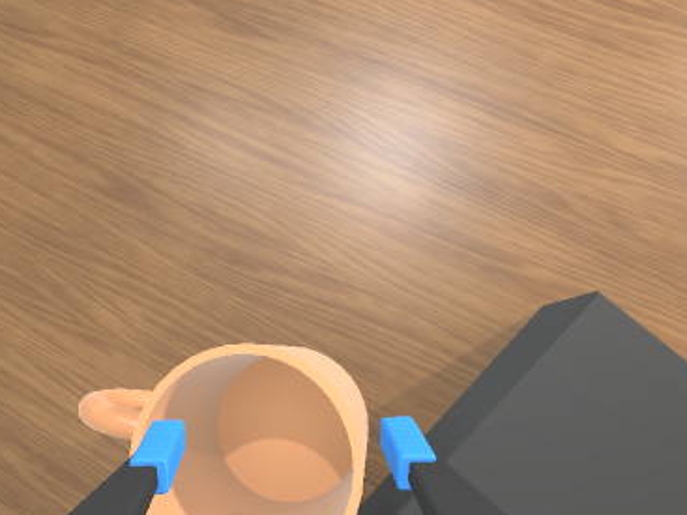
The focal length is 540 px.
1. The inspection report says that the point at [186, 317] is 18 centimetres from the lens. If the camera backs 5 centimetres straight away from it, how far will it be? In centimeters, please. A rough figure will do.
23 centimetres
